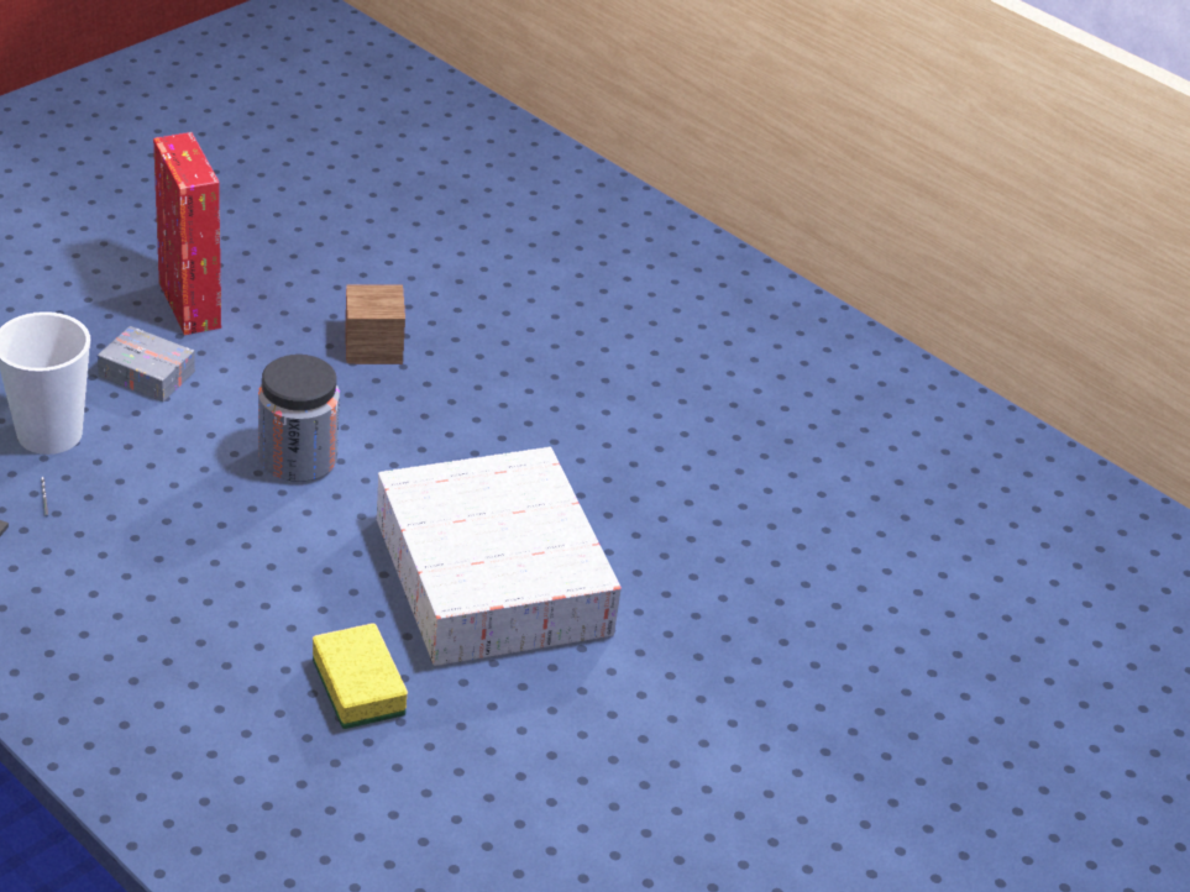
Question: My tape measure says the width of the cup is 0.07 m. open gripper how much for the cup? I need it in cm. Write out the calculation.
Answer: Physical span = 7.0 cm (given)
So the width is 7.0 cm.
